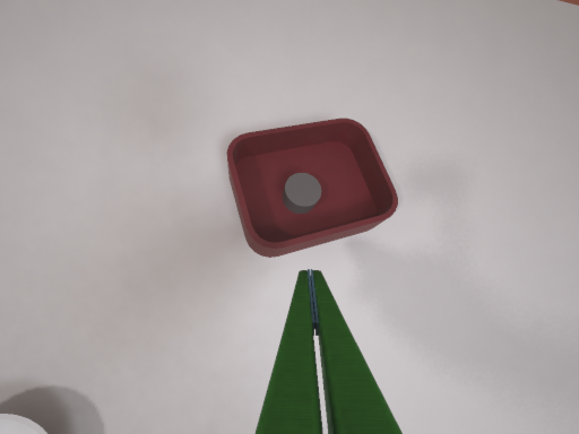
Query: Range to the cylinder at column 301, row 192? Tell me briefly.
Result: Maybe 259 millimeters.
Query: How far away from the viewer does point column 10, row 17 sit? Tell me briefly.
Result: About 300 millimeters.
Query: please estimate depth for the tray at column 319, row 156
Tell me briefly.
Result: It's 301 millimeters away.
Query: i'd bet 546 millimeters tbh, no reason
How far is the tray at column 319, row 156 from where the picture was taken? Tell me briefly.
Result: Looks like 301 millimeters.
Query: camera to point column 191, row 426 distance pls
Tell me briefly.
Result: About 203 millimeters.
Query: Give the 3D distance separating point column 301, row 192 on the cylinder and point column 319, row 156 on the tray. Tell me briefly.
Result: Close to 65 millimeters.
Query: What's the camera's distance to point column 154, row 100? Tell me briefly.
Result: Approximately 294 millimeters.
